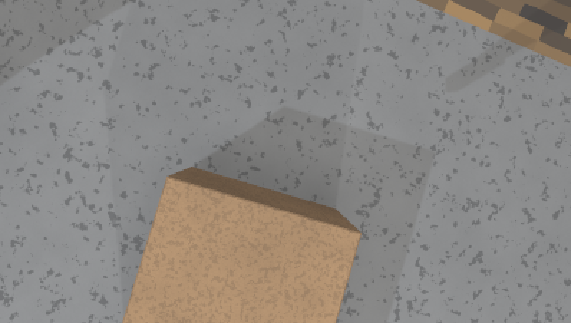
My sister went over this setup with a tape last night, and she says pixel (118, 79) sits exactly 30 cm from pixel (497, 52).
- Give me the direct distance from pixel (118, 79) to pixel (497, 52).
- 30 cm.
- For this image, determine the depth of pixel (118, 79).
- 41 cm.
